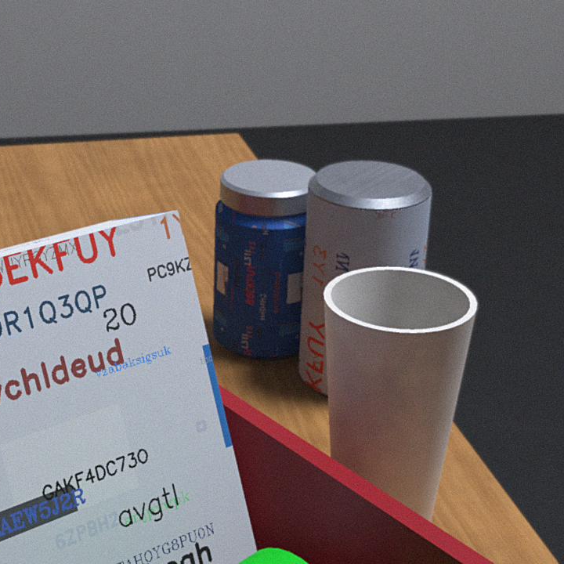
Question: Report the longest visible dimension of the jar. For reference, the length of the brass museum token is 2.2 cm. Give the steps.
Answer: Distance from the camera ≈ 79.3 cm
Opposite edges: (250, 358), (268, 159)
Size in the image = √((268 - 250)² + (358 - 159)²) = 200 px
Focal length ≈ 1360 px
Physical size = distance from the camera · size in the image / focal length = 79.3 · 200 / 1360 = 11.7 cm
